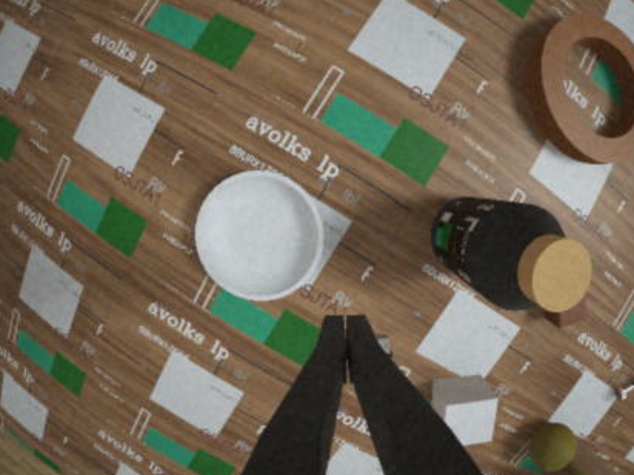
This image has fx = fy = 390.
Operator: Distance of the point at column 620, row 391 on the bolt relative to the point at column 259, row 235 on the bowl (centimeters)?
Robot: ~33.7 centimeters.
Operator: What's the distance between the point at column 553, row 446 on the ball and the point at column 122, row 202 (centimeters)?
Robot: ~37.8 centimeters.
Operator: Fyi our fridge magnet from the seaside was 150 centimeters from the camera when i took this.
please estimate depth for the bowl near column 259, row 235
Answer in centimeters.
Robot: ~25.2 centimeters.
